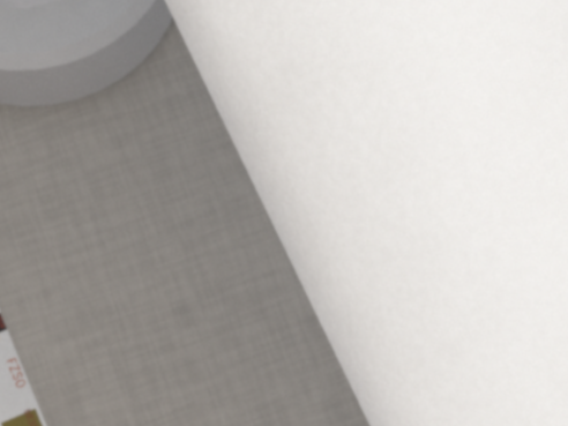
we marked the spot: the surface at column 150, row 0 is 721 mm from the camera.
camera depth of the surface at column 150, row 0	721 mm
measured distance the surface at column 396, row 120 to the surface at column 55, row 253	533 mm
